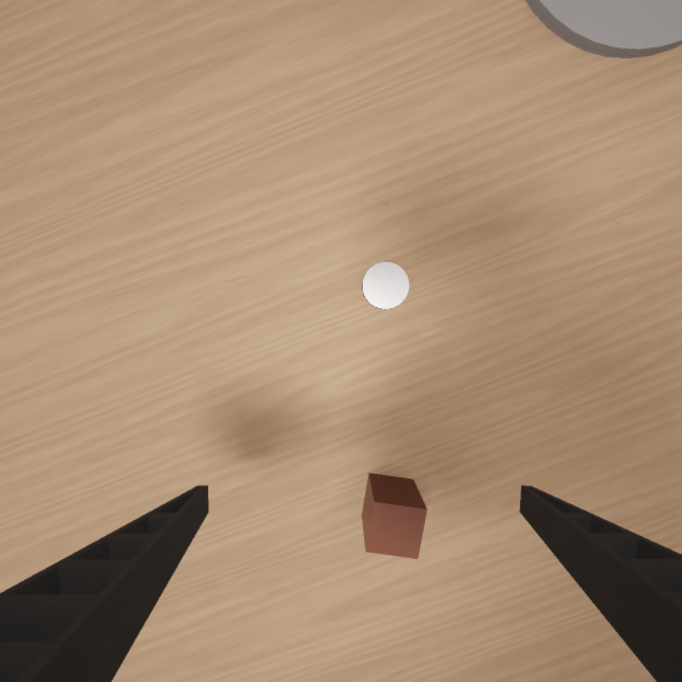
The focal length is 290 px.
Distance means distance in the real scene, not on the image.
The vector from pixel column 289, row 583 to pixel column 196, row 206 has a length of 168 millimetres.
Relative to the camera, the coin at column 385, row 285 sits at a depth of 117 millimetres.
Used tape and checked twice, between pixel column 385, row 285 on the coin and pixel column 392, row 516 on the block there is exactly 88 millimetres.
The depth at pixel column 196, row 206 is 116 millimetres.
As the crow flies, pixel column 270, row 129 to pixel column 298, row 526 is 166 millimetres.
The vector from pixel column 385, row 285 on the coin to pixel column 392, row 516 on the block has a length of 88 millimetres.
